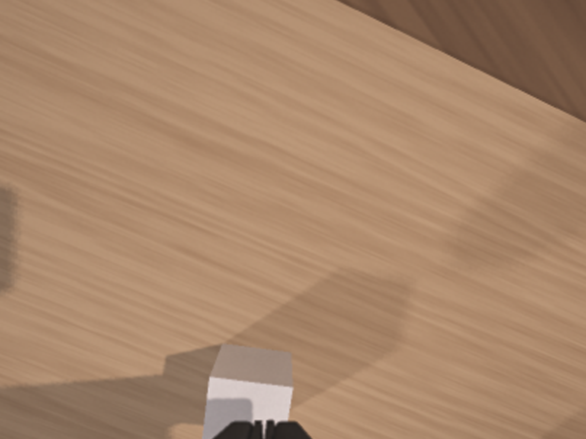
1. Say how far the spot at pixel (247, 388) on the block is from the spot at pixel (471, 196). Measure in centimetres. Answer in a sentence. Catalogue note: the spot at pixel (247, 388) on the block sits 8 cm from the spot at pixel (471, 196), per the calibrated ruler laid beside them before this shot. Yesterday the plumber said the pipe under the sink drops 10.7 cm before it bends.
No need to estimate: it's 8 centimeters.
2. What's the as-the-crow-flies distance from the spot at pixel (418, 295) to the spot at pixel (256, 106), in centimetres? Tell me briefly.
Straight line: 7 centimeters.
